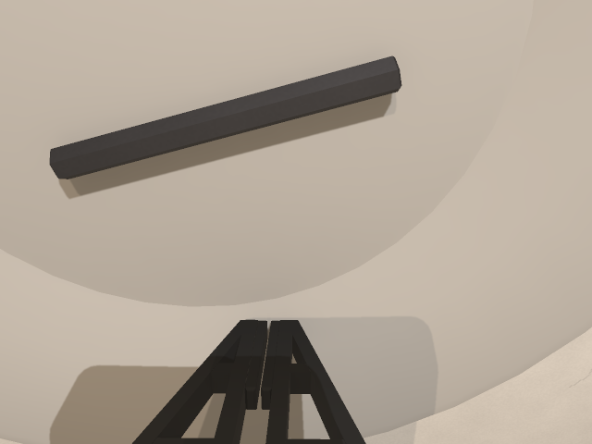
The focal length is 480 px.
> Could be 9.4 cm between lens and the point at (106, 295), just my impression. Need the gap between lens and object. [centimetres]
12
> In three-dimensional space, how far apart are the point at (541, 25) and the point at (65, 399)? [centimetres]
14.1
